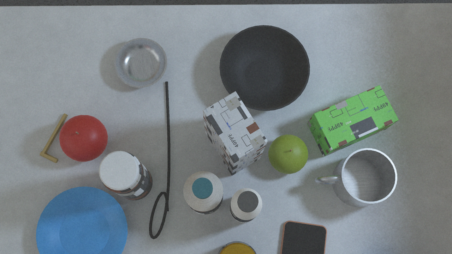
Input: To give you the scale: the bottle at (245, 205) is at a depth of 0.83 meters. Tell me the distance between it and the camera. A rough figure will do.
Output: 0.83 meters
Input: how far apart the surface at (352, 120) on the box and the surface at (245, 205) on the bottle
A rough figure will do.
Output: 0.26 meters
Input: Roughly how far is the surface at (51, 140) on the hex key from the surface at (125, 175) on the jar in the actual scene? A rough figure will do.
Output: 0.25 meters
